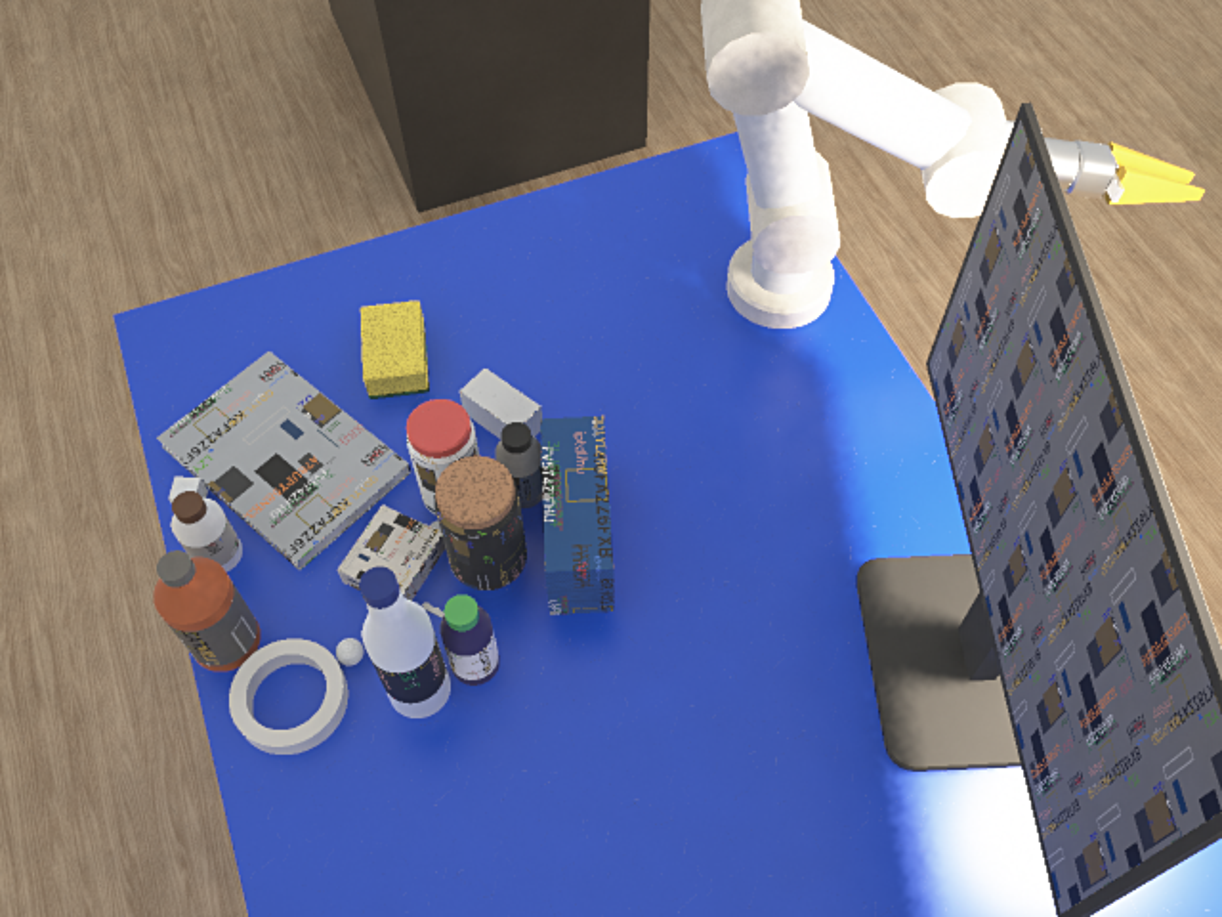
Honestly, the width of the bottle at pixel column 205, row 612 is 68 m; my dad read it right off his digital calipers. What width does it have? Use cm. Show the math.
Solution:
68 m can't be right, so I'll go by the picture.
Depth ≈ 106.2 cm
Edge pixels: (174, 632), (234, 585)
Size in the image = √((234 - 174)² + (632 - 585)²) = 76 px
Focal length ≈ 1170 px
True size = depth × size in the image / focal length = 106.2 × 76 / 1170 = 6.9 cm
